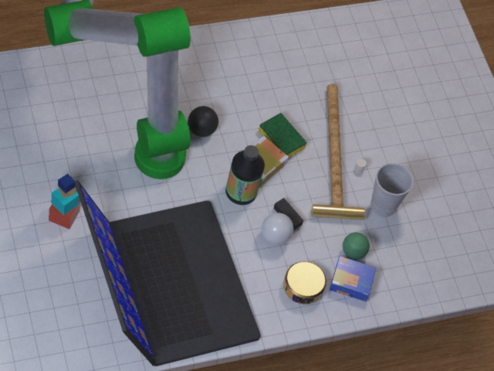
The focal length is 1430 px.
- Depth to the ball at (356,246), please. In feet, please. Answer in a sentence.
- Its depth is about 9.6 feet.
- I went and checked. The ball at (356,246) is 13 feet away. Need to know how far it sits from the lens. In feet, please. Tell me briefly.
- Using the given value, 13 feet.
